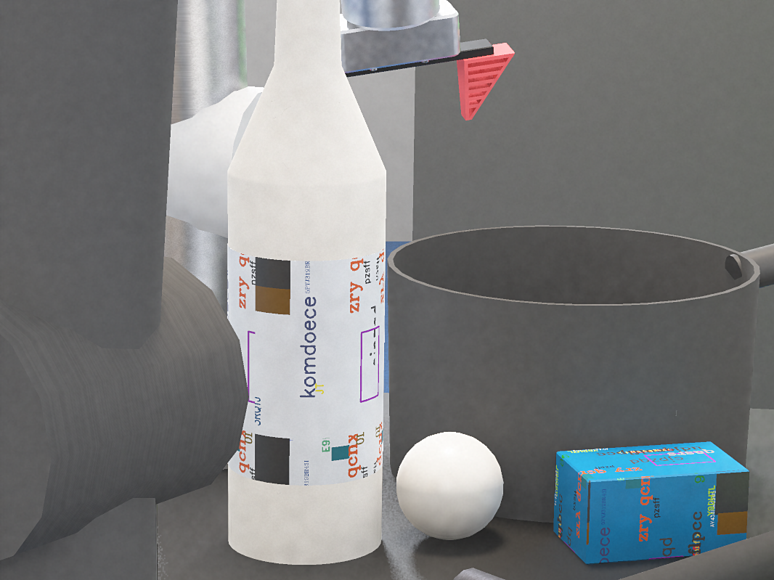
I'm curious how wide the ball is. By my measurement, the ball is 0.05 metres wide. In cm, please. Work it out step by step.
Actual size = 5.0 cm (given)
So the width is 5.0 cm.
